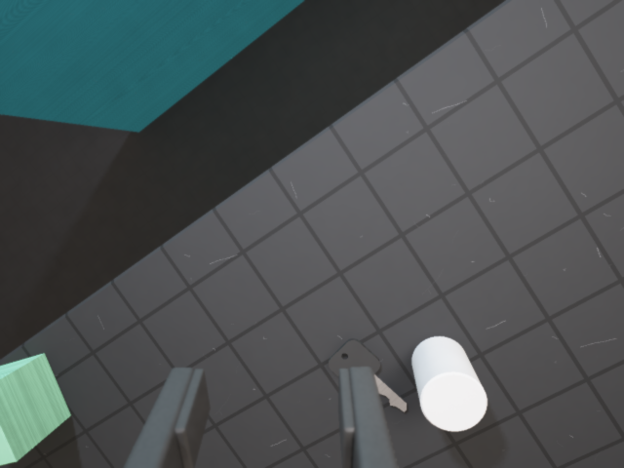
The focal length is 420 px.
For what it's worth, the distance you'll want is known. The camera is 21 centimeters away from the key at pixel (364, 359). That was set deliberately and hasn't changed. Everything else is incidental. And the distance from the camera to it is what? It's 21 centimeters.
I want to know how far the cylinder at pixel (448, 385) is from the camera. That's 17.1 centimeters.
